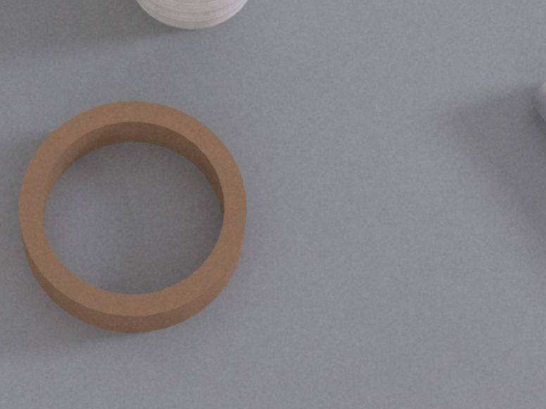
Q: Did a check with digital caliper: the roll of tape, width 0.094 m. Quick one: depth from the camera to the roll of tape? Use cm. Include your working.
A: Real size = 9.4 cm (your figure)
Opposite edges: (19, 216), (245, 216)
Size in the image = 245 - 19 = 226 px
Focal length: about 2470 px
Depth = focal length * real size / size in the image = 2470 * 9.4 / 226 = 102.7 cm
